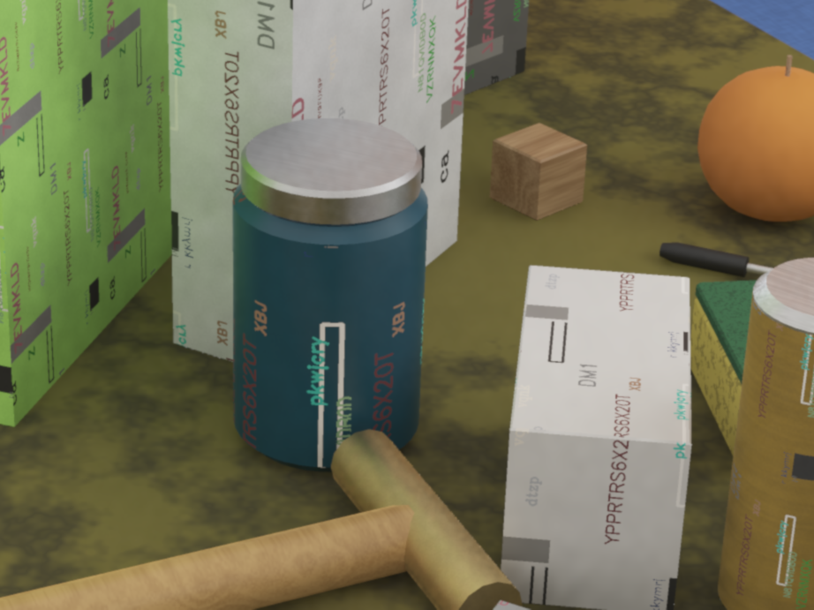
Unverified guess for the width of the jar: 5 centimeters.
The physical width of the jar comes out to 7 centimeters.
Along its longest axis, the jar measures 14 centimeters.
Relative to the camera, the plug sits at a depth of 109 centimeters.
